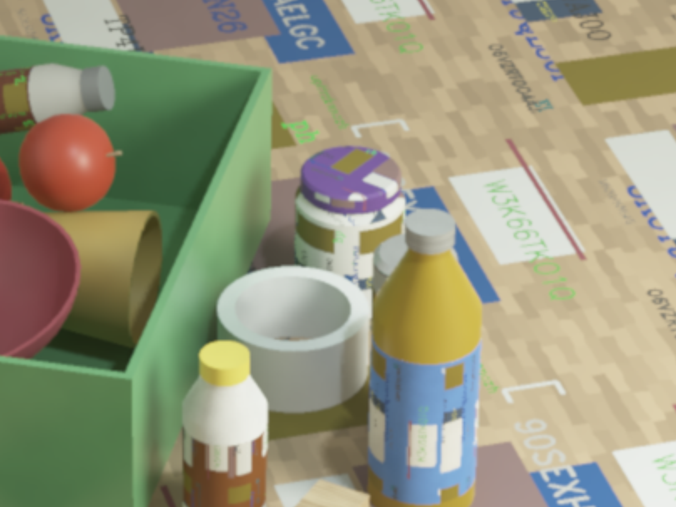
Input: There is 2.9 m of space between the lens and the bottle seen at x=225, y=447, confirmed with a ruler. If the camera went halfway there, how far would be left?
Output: 1.45 m.
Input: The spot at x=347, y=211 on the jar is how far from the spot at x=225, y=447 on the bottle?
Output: 0.29 m.
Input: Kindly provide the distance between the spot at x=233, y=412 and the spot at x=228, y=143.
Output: 0.43 m.
